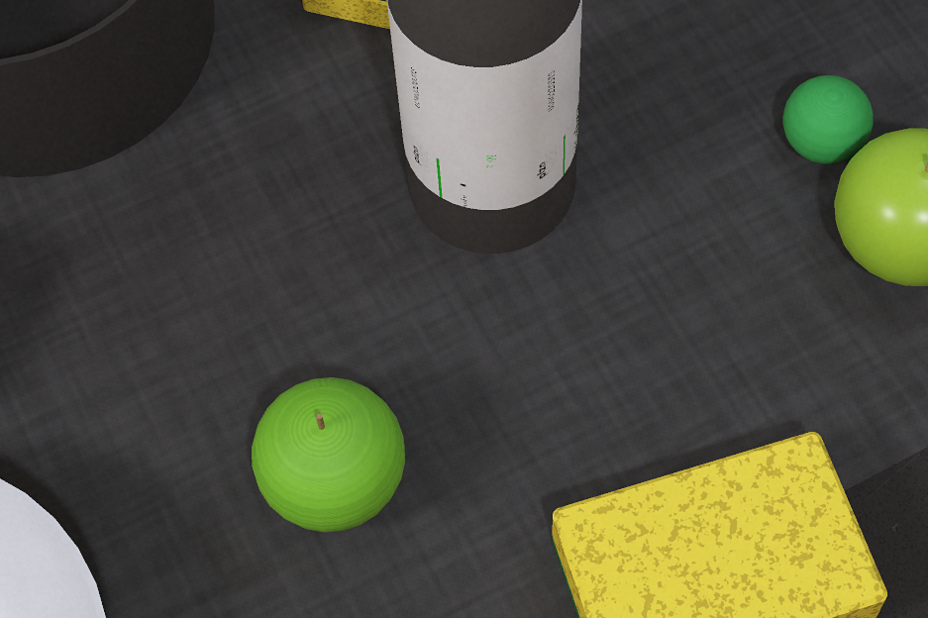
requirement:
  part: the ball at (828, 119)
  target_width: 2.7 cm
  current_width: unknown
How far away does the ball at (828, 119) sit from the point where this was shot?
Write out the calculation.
Physical size ≈ 3.8 cm
Edges: (796, 151), (859, 88)
Size in pixels = √((859 - 796)² + (151 - 88)²) = 89 px
Focal length ≈ 1930 px
Depth = focal length × physical size / size in pixels = 1930 × 3.8 / 89 = 82.4 cm
